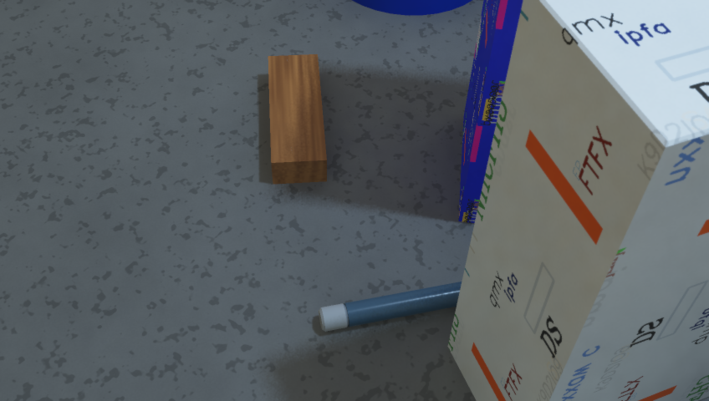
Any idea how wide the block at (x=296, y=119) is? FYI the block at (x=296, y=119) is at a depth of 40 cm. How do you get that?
Depth = 40.0 cm (from the question)
Edges: (270, 120), (322, 117)
Size in the image = sqrt((322 - 270)^2 + (120 - 117)^2) = 52 px
Focal length: about 820 px
Physical size = depth * size in the image / focal length = 40.0 * 52 / 820 = 2.5 cm
